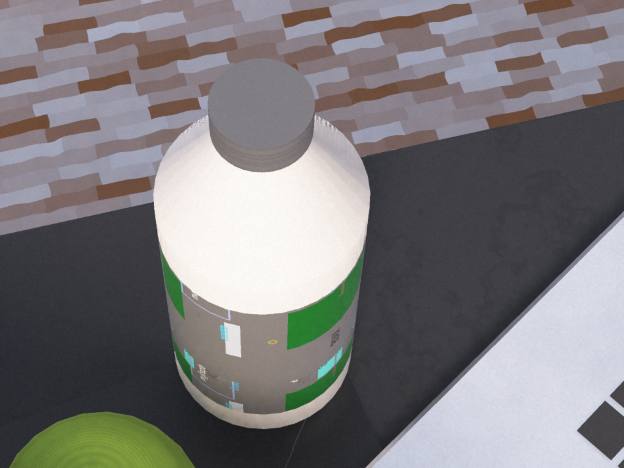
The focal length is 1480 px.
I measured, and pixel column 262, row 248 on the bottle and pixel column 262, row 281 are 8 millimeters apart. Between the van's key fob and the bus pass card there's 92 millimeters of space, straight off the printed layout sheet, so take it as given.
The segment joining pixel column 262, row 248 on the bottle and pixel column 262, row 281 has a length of 8 millimeters.
